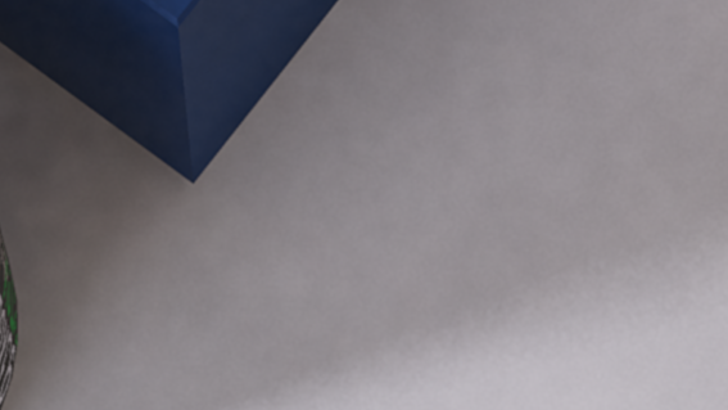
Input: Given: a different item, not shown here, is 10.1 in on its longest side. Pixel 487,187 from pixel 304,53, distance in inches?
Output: Around 1.5 in
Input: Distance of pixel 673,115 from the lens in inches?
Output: Around 30 in
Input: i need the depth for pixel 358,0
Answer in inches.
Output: Around 30.2 in
